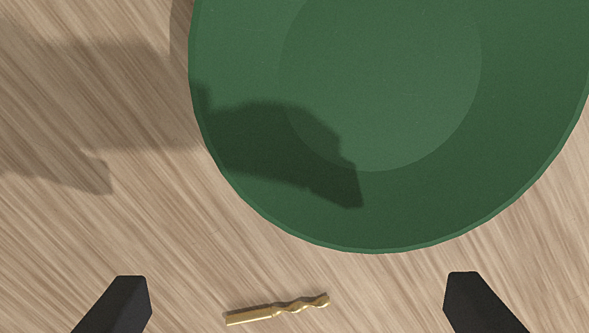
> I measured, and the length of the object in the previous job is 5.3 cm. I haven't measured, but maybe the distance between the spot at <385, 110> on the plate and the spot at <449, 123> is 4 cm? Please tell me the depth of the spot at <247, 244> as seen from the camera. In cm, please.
20 cm
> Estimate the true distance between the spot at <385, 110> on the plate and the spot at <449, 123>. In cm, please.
3.4 cm
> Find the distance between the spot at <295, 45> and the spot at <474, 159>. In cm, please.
10.6 cm
